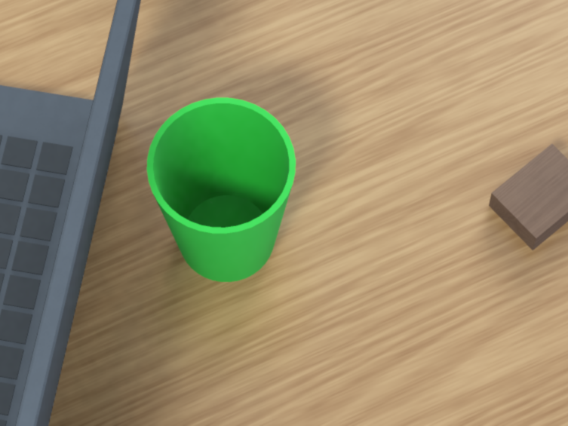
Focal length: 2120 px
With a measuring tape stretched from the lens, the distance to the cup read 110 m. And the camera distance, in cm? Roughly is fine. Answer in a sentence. About 110 cm, going by the photo. Is 110 m a typo?
